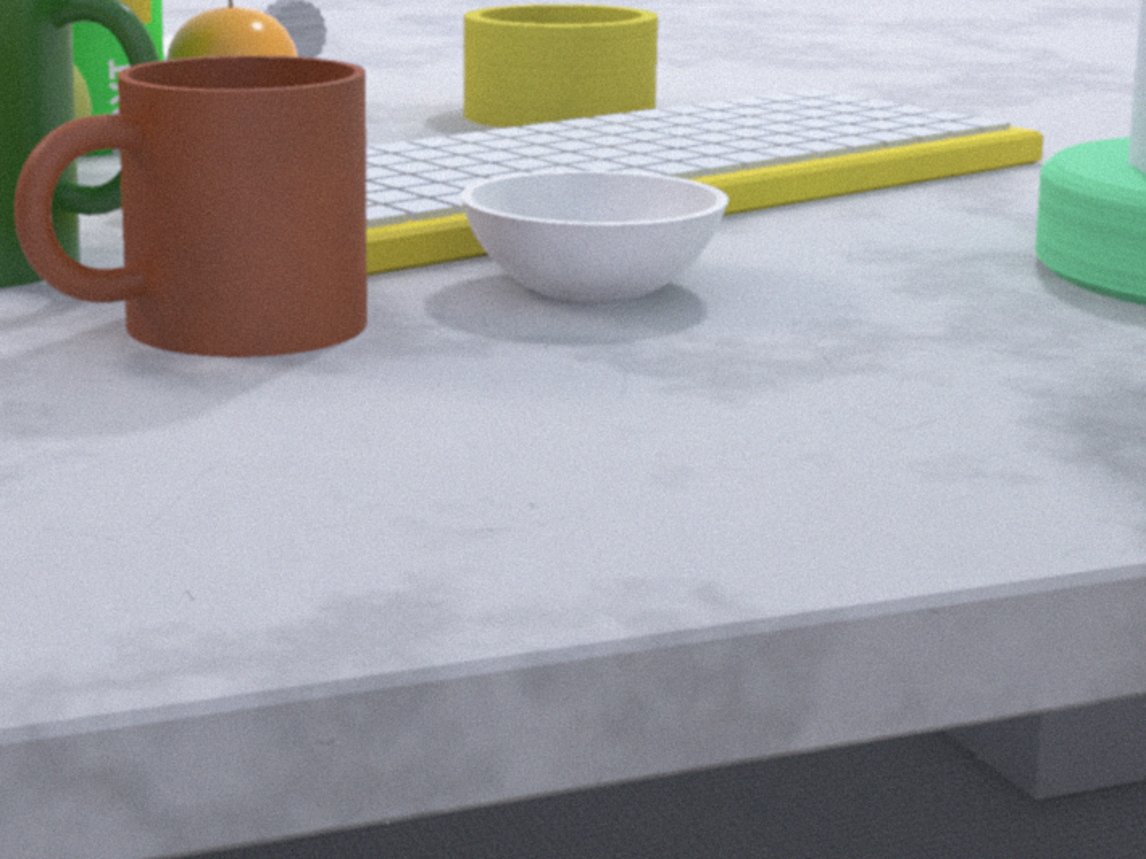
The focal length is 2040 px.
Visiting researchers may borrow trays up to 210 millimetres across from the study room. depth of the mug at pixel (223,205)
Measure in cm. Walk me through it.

True span ≈ 10.0 cm
Edges: (15, 206), (366, 206)
Apparent span = 366 - 15 = 351 px
Depth = focal length · true span / apparent span = 2040 · 10.0 / 351 = 58.1 cm
